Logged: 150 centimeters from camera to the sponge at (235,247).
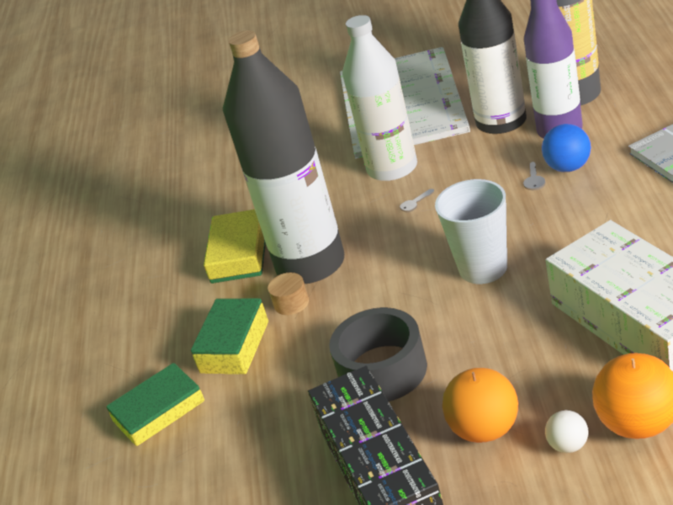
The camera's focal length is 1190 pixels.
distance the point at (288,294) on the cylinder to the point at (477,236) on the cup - 23.6 centimeters
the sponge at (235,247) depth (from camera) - 150 centimeters
